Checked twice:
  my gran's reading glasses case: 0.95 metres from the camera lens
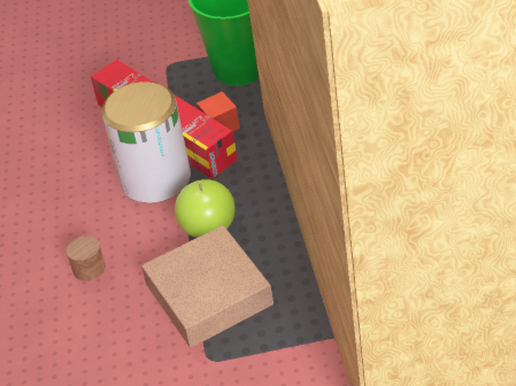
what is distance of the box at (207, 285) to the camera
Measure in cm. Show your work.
Physical size ≈ 9.3 cm
Edges: (164, 307), (251, 261)
Size in the image = √((251 − 164)² + (307 − 261)²) = 98 px
Focal length ≈ 1310 px
Distance from the camera = focal length × physical size / size in the image = 1310 × 9.3 / 98 = 124.3 cm
